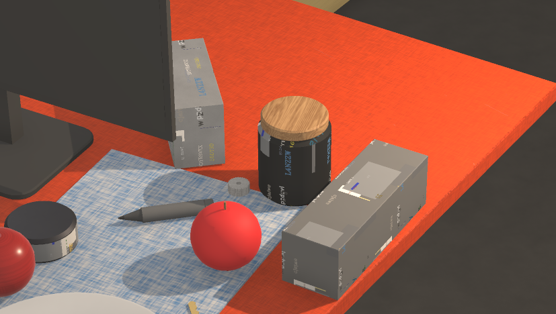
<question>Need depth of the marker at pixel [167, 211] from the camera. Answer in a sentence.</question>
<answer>The depth of the marker at pixel [167, 211] is 2.15 meters.</answer>
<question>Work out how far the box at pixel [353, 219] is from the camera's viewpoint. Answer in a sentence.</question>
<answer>Seen from the camera, the box at pixel [353, 219] lies at a depth of 2.04 meters.</answer>
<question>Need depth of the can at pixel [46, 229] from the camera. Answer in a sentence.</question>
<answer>The camera sees the can at pixel [46, 229] at a depth of 2.09 meters.</answer>
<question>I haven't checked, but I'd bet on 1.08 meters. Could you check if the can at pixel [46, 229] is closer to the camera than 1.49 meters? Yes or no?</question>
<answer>No</answer>
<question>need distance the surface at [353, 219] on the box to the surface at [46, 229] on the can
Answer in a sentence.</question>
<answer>A string stretched from the surface at [353, 219] on the box to the surface at [46, 229] on the can would measure 0.36 meters.</answer>
